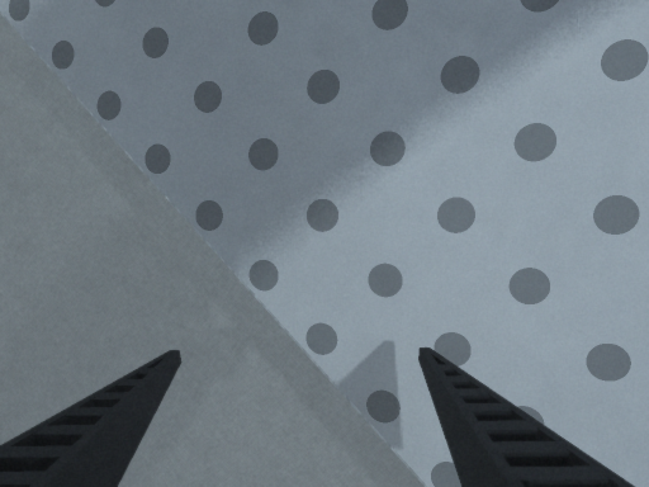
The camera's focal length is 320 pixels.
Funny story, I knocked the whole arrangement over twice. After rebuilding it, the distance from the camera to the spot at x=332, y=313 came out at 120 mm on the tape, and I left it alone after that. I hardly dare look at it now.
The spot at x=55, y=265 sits 898 mm from the camera.
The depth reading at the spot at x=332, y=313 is 120 mm.
